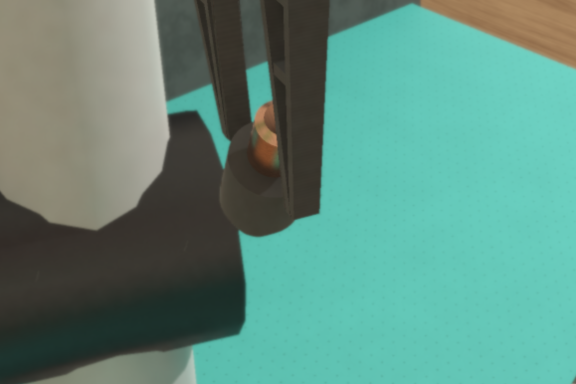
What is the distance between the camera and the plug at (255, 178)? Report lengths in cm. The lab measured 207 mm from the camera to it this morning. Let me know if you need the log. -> 20.7 centimetres
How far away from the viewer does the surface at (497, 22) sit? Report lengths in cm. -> 248.4 centimetres
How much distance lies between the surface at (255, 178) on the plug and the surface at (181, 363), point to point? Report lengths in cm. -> 34.6 centimetres
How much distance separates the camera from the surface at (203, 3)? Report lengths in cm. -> 22 centimetres
